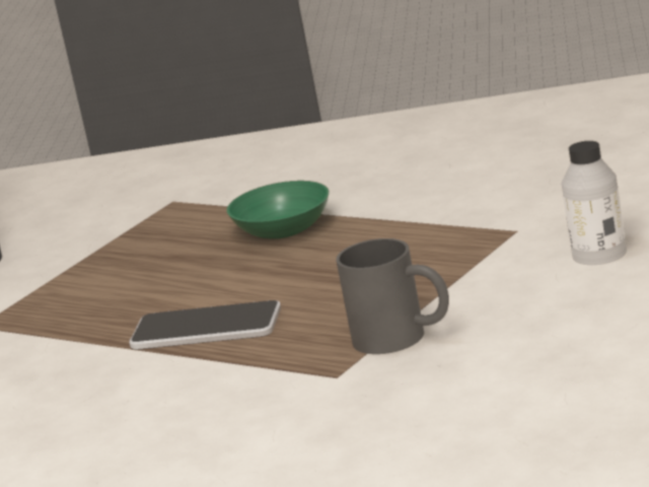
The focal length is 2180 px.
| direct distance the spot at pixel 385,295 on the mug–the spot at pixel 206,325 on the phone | 0.22 m. |
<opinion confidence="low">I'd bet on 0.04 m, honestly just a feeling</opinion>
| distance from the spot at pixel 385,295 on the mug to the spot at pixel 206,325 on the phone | 0.22 m. |
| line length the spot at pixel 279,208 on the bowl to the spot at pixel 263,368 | 0.38 m. |
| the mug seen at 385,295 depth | 1.98 m. |
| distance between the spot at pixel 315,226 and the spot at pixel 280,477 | 0.55 m. |
